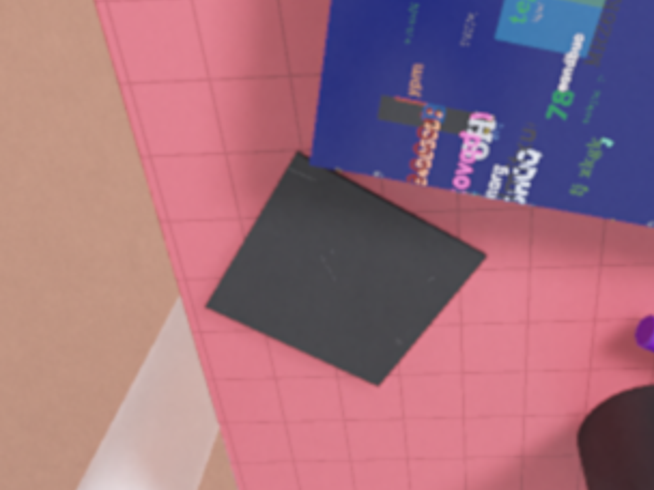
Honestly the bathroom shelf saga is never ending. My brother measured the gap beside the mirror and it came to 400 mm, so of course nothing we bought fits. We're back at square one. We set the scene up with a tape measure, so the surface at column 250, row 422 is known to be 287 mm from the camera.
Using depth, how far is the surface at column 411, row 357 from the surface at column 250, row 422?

76 mm.

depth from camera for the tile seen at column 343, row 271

234 mm.

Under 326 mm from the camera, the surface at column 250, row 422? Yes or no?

Yes.

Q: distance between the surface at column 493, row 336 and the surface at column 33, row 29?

941 mm.

